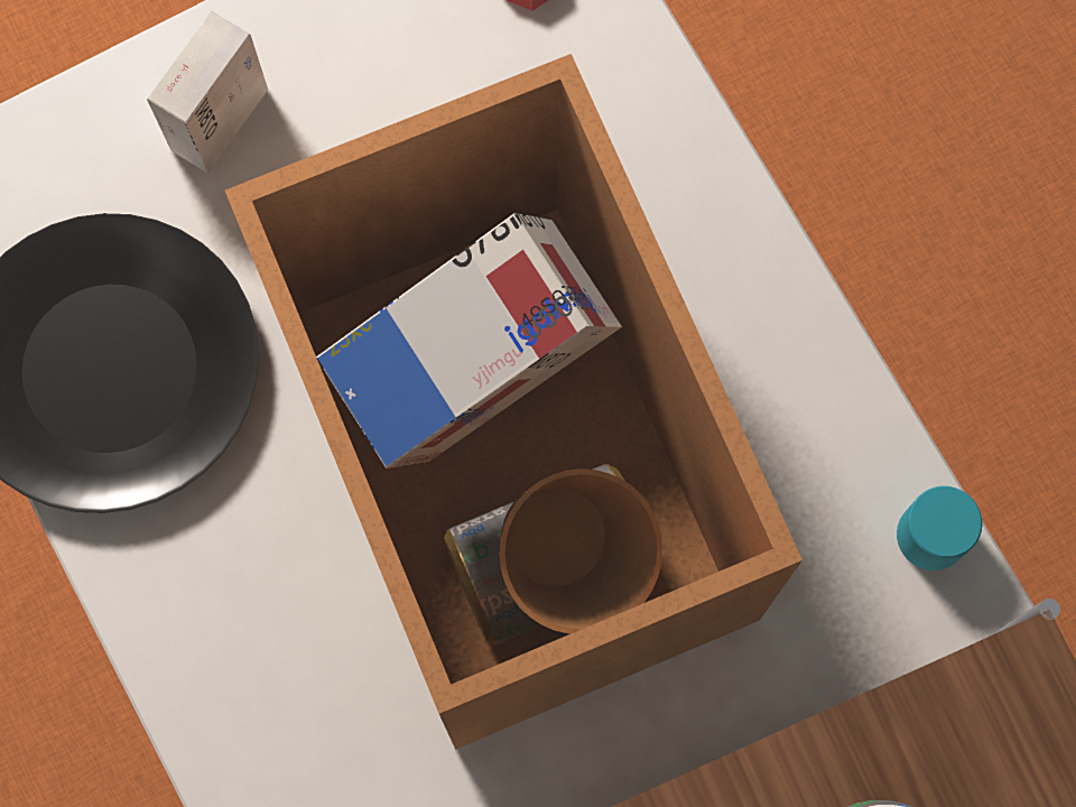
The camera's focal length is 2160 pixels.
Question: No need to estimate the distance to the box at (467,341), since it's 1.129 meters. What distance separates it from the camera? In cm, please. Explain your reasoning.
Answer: Distance = 112.9 cm (from the question)
No estimate is needed, so the answer is 112.9 cm.
